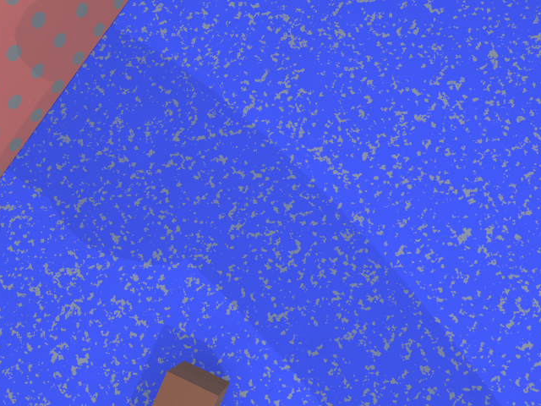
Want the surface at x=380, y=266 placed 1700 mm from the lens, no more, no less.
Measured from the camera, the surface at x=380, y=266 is 251 mm away.
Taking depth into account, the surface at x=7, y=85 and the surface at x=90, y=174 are 265 mm apart.
